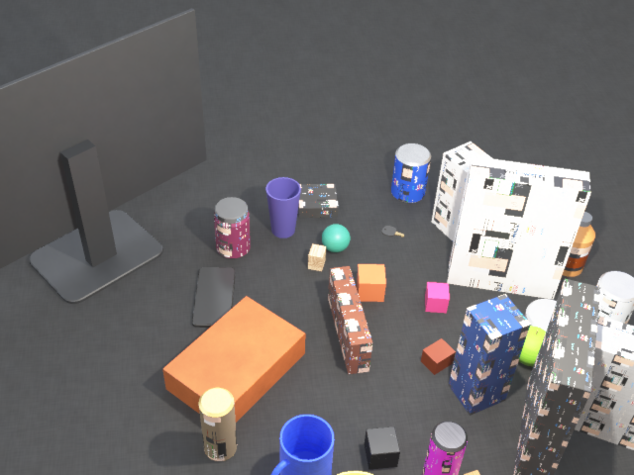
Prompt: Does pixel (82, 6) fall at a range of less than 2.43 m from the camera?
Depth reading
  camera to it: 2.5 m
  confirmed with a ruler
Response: no

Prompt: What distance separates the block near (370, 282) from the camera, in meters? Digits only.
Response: 1.66

